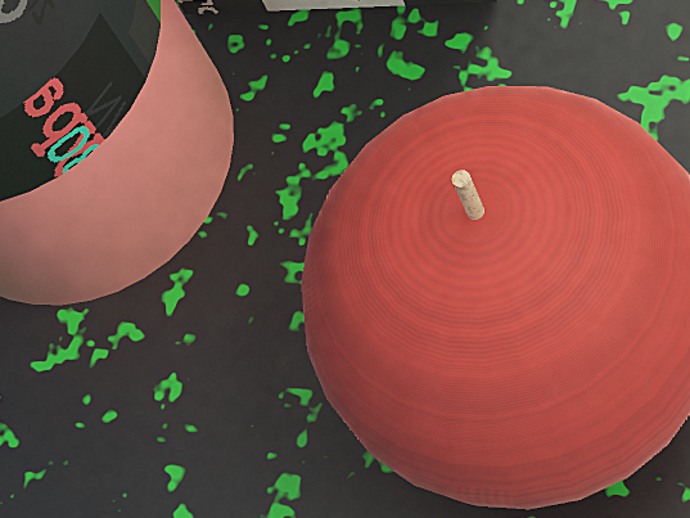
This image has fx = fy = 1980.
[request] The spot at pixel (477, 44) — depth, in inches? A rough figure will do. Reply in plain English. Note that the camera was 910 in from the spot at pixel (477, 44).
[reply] About 14 in, going by the photo. Is 910 in a typo?
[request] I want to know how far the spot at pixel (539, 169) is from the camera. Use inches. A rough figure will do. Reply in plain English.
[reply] 11 in from the camera.
